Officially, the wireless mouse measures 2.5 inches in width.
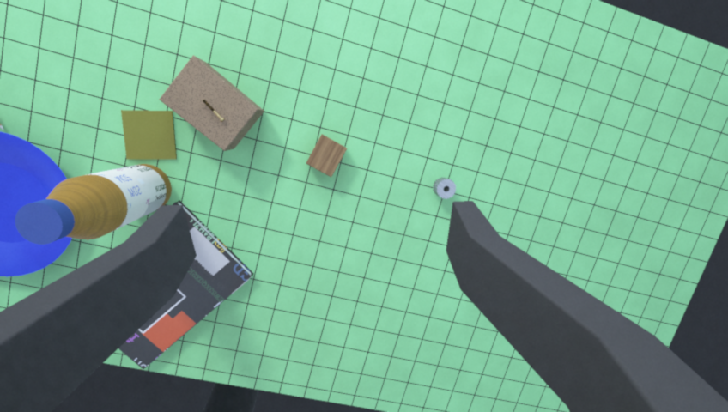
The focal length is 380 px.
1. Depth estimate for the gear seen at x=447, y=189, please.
17.5 inches
